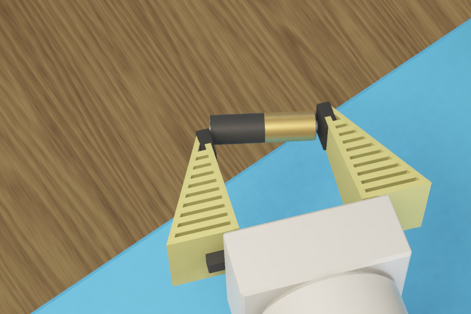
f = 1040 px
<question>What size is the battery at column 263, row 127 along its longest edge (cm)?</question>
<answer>5 cm</answer>
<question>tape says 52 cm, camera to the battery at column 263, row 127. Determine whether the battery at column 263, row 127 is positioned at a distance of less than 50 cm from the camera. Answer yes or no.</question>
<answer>No</answer>
